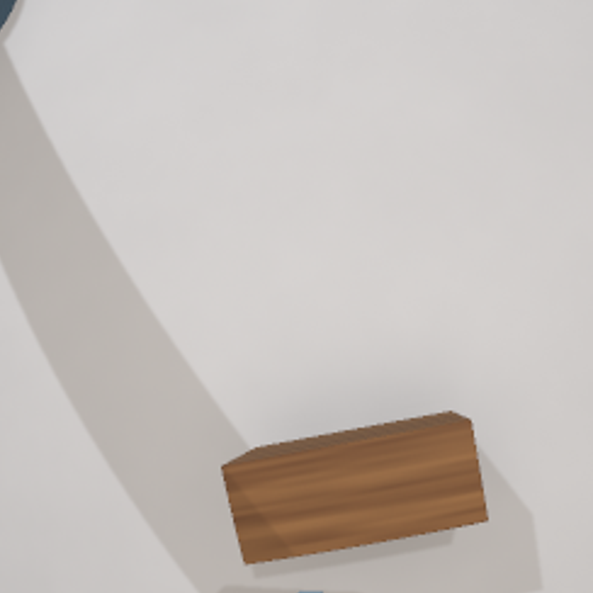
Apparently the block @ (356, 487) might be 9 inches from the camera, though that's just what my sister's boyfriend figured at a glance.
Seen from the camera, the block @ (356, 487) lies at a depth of 6 inches.
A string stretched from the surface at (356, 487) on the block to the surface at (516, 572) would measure 4 inches.
